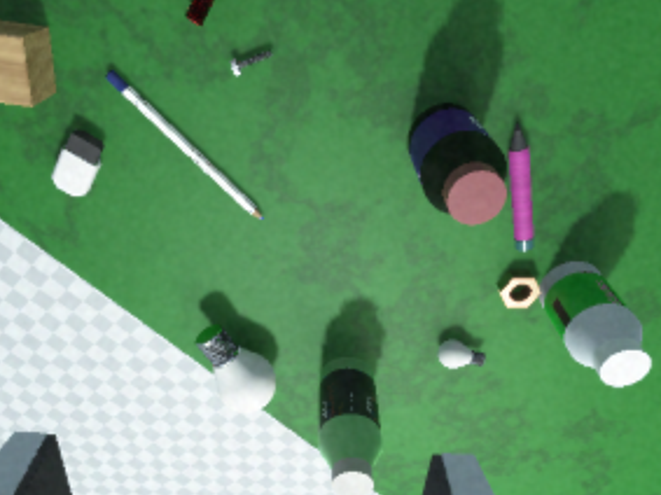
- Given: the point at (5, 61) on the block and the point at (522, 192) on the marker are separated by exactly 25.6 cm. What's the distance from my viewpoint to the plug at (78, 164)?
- It's 28.9 cm away.
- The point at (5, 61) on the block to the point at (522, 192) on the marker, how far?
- Using the given value, 25.6 cm.
